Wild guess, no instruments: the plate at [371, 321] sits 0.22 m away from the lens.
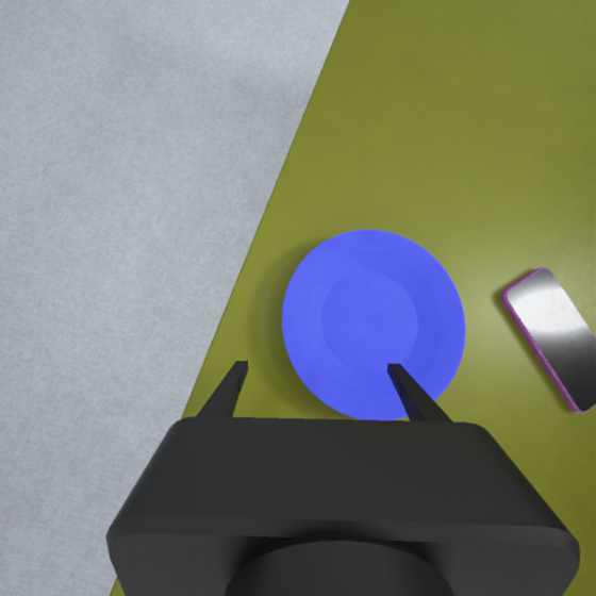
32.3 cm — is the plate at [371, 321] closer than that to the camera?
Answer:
yes
